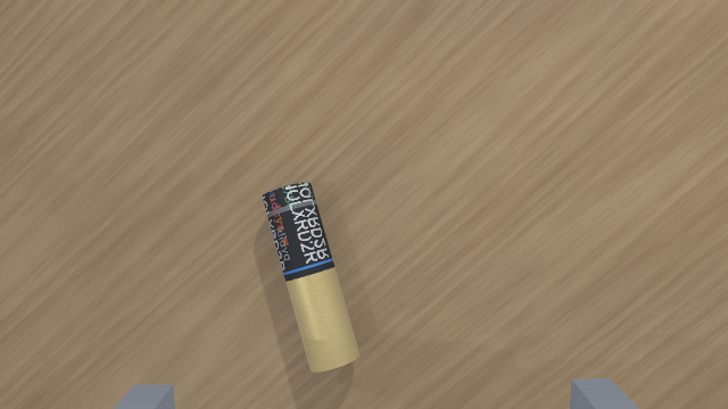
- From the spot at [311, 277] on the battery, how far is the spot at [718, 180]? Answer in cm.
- About 14.1 centimetres
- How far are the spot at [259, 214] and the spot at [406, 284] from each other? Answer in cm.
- About 6.3 centimetres
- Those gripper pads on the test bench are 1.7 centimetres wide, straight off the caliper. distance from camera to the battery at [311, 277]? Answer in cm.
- About 16.8 centimetres
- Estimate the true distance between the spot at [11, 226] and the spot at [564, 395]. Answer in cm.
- About 23 centimetres
